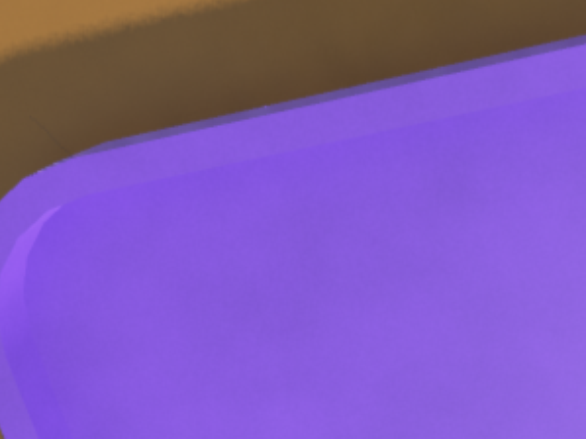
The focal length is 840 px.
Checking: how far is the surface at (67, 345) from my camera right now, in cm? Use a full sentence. The camera is separated from the surface at (67, 345) by 19.5 cm.
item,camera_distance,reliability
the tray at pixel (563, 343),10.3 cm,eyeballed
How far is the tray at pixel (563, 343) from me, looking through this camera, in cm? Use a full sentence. The z-distance from the camera to the tray at pixel (563, 343) is 17 cm.
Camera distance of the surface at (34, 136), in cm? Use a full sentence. The camera sees the surface at (34, 136) at a depth of 18.4 cm.
